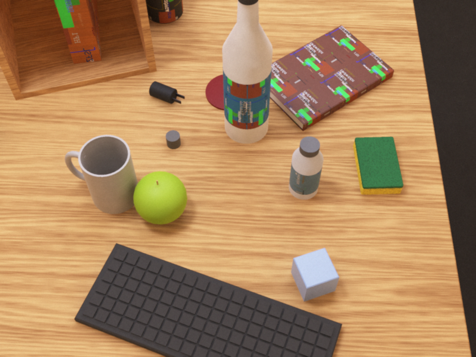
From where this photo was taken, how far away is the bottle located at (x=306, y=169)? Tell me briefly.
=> That's 947 mm.
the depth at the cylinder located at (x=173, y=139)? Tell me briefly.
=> The camera is 1057 mm from the cylinder located at (x=173, y=139).
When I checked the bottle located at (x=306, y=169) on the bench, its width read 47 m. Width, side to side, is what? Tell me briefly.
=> That 47 m doesn't fit this picture. I'd estimate 47 mm.
